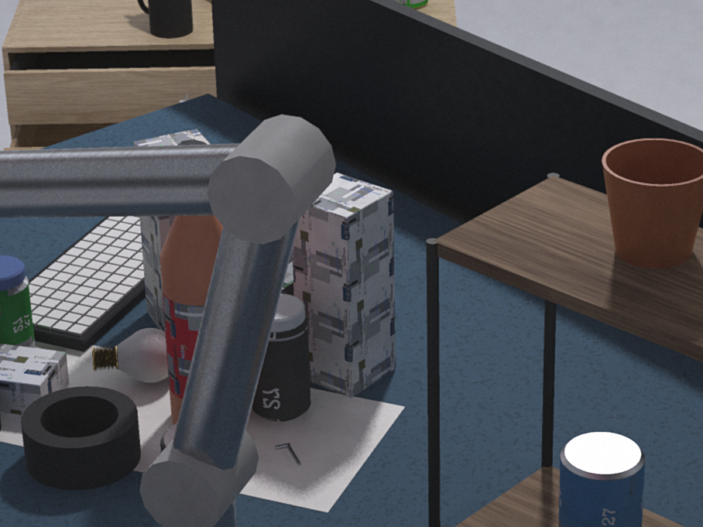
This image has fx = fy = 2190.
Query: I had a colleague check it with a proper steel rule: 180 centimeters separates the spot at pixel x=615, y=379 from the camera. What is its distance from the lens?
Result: 180 centimeters.
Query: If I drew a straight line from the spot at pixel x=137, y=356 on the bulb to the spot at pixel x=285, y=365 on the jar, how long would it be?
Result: Around 14 centimeters.
